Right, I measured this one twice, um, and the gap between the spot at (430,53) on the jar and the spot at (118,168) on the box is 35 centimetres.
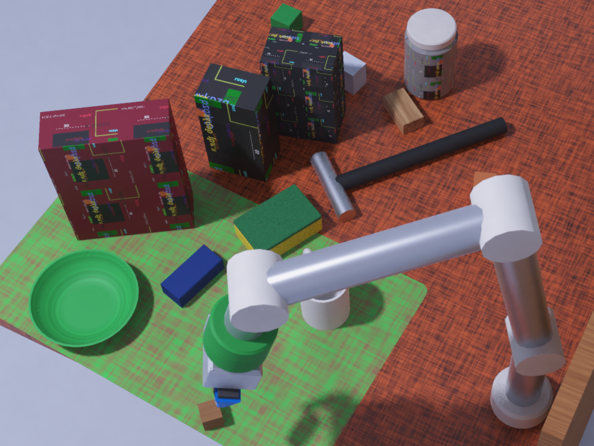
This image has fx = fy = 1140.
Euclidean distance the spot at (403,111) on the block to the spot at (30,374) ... 86.3 centimetres.
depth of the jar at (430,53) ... 118.9 centimetres.
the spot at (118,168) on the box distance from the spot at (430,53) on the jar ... 35 centimetres.
